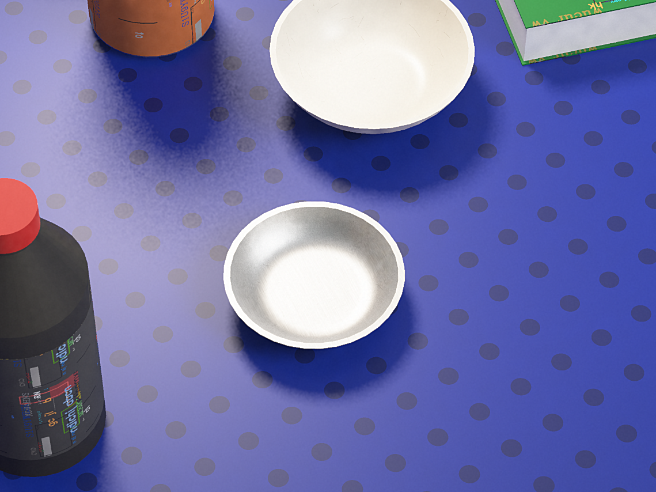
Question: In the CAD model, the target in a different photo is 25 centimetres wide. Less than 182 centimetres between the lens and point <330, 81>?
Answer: yep

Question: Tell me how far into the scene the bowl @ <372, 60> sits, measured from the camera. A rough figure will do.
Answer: around 131 centimetres

